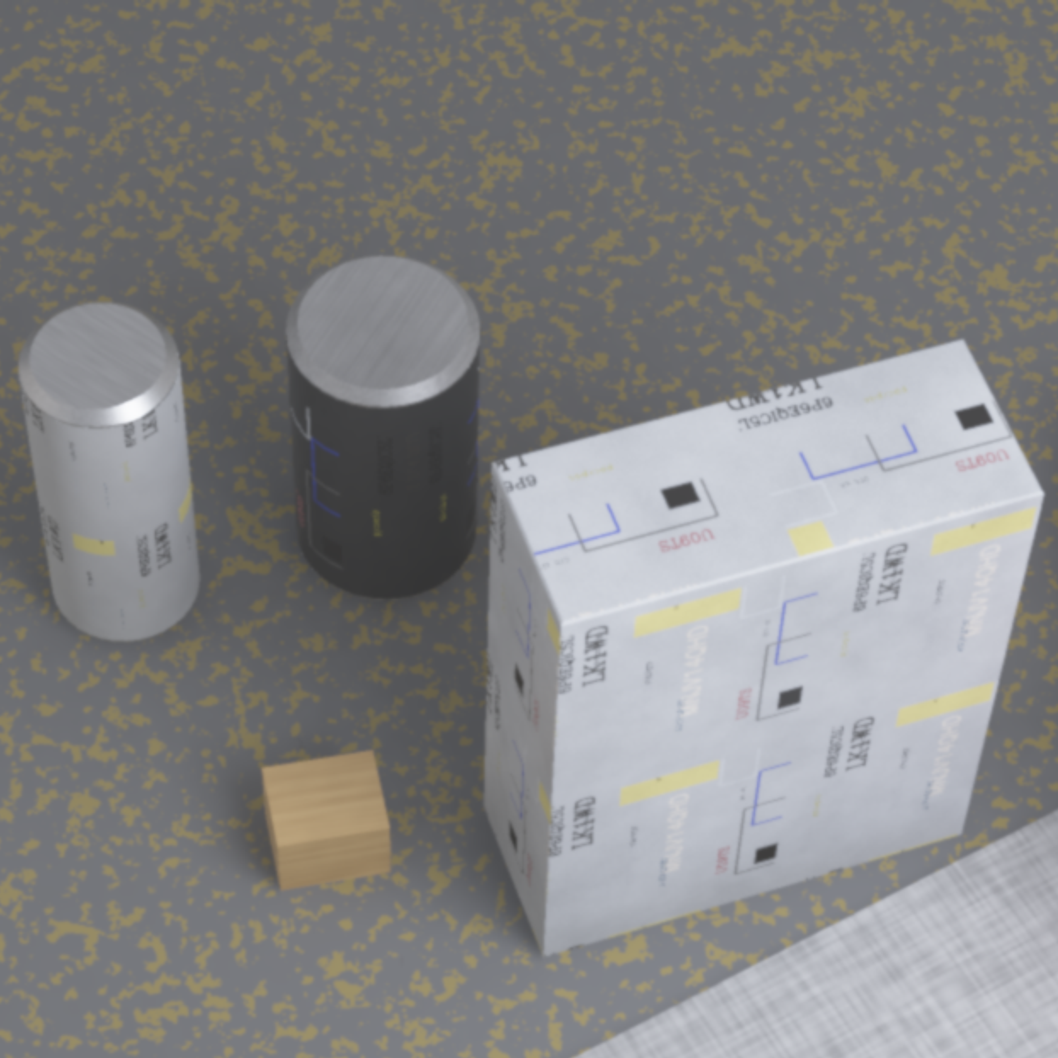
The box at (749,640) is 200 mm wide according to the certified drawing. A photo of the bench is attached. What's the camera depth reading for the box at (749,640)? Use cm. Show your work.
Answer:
Physical size = 20.0 cm (given)
Edge pixels: (487, 717), (1022, 577)
Apparent size = √((1022 − 487)² + (717 − 577)²) = 553 px
Focal length ≈ 3570 px
Distance from the camera = focal length × physical size / apparent size = 3570 × 20.0 / 553 = 129.1 cm
